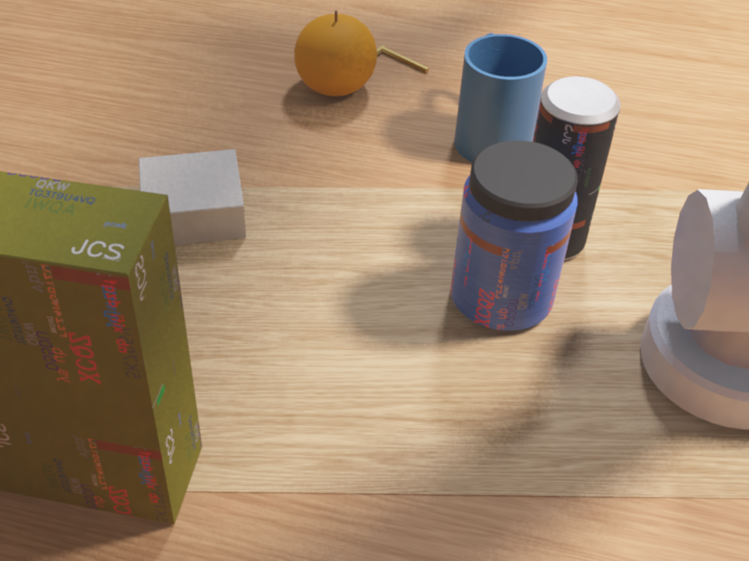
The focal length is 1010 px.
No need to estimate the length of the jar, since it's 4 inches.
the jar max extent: 4 inches
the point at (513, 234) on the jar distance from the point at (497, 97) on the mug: 5.8 inches
